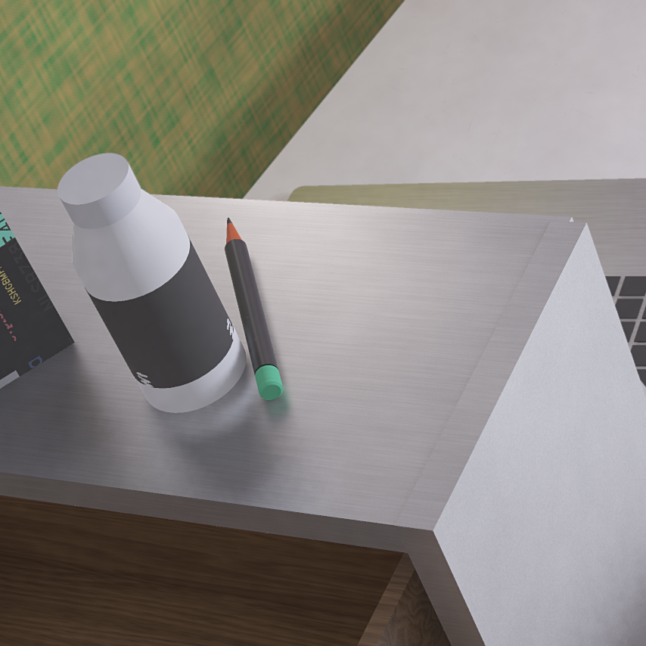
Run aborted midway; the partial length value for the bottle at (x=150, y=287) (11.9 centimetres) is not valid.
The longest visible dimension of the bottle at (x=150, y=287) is 11.6 centimetres.
